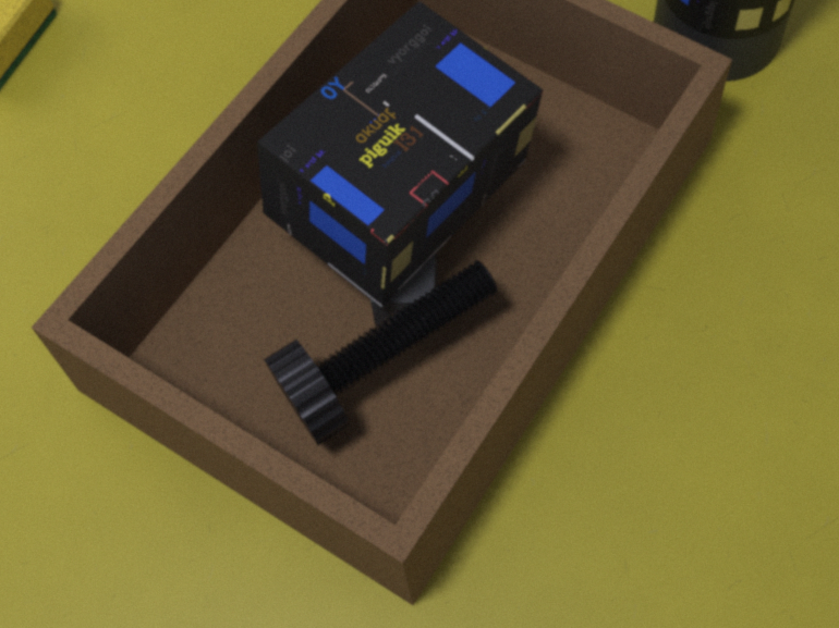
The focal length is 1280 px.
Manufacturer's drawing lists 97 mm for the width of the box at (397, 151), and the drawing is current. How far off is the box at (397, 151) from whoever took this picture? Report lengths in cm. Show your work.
True size = 9.7 cm (your figure)
Opposite edges: (302, 243), (489, 51)
Size in pixels = √((489 − 302)² + (243 − 51)²) = 268 px
Depth = focal length × true size ÷ size in pixels = 1280 × 9.7 ÷ 268 = 46.3 cm
